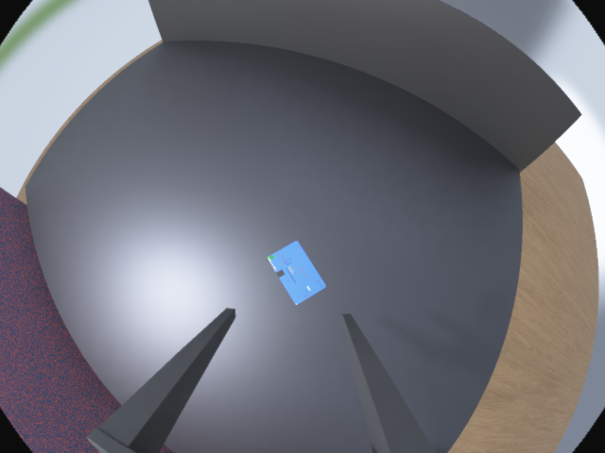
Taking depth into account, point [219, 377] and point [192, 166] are 38.9 centimeters apart.
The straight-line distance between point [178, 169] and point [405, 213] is 45.4 centimeters.
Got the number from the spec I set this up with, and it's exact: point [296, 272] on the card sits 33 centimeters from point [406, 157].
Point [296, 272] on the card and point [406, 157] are 33 centimeters apart.
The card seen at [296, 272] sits 32.9 centimeters from the camera.
